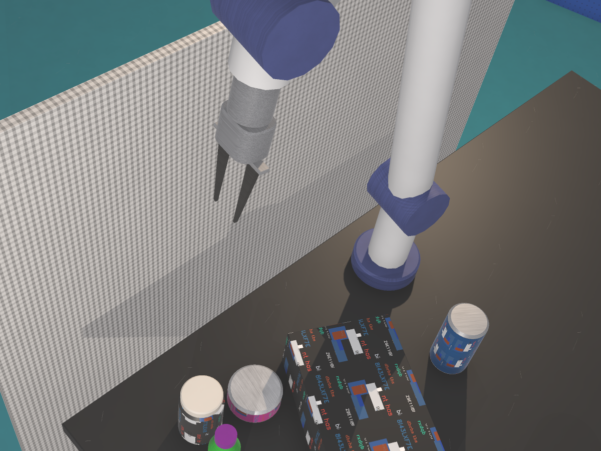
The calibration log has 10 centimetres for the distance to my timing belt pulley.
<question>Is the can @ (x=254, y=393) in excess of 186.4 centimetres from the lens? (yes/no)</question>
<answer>no</answer>
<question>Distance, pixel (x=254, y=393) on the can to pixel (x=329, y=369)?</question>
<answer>12.1 centimetres</answer>
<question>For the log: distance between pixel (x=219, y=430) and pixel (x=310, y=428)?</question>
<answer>17.2 centimetres</answer>
